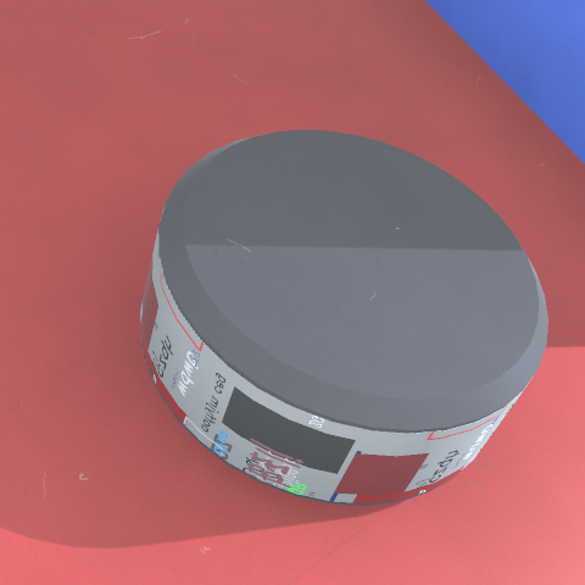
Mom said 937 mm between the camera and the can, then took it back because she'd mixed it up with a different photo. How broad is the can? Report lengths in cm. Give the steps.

Depth ≈ 19.2 cm
Endpoints: (165, 203), (497, 425)
Apparent size = √((497 - 165)² + (425 - 203)²) = 399 px
Focal length ≈ 950 px
True size = depth · apparent size / focal length = 19.2 · 399 / 950 = 8.1 cm
